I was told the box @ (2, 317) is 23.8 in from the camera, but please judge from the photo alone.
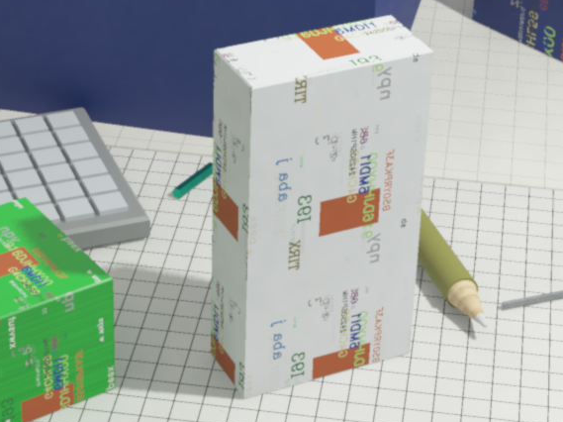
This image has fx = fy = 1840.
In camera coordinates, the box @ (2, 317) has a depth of 32.8 in.
